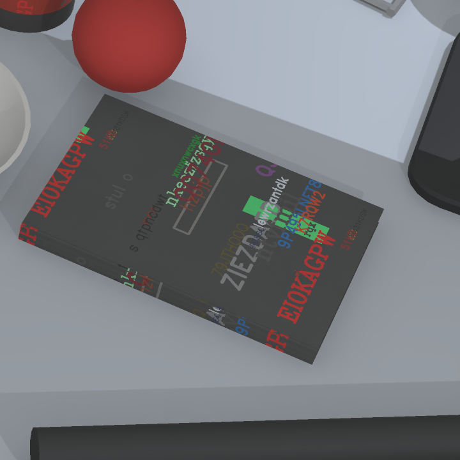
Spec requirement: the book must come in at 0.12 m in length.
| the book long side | 0.18 m |
